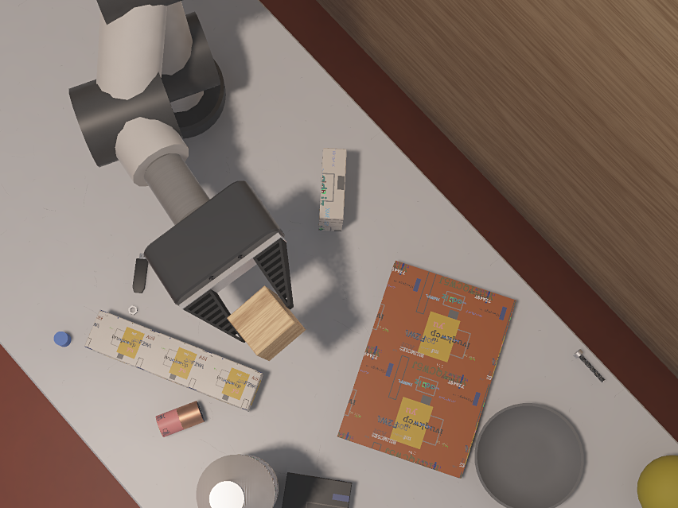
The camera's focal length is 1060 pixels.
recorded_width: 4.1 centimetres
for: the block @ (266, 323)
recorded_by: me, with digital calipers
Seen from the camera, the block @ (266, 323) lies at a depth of 82.1 centimetres.
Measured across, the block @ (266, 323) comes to 4.1 centimetres.
